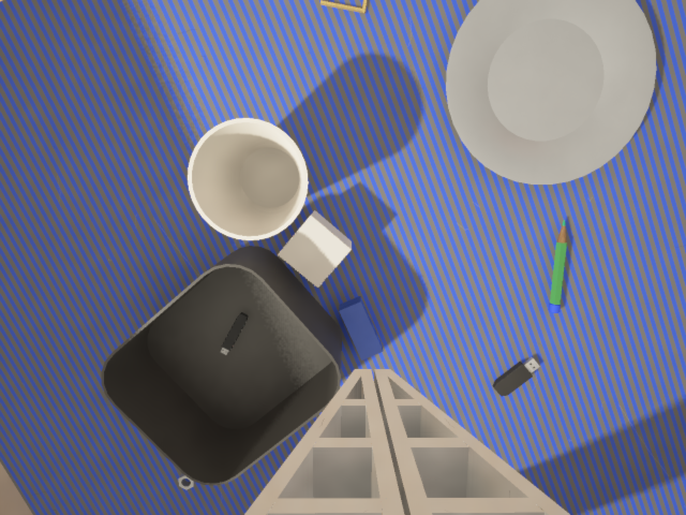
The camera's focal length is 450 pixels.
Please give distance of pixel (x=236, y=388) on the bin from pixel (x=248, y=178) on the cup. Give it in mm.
222 millimetres
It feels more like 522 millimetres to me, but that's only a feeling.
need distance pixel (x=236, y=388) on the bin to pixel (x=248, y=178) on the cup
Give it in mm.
222 millimetres
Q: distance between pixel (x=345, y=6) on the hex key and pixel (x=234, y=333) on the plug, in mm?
328 millimetres
